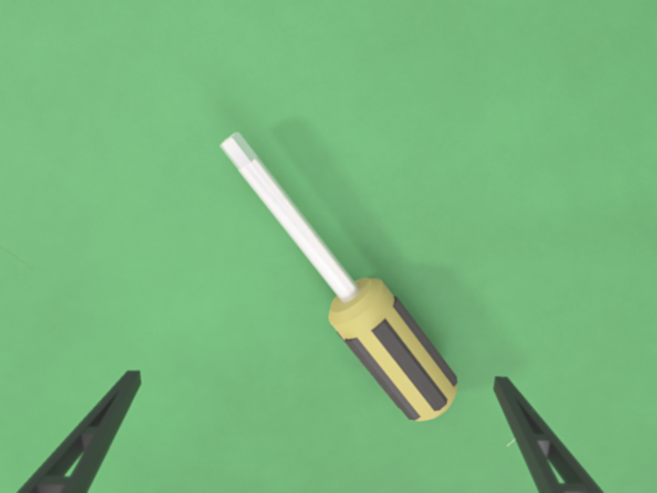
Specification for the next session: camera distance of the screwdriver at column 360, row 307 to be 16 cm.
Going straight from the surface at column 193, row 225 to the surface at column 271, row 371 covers 7 cm.
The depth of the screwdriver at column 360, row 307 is 20 cm.
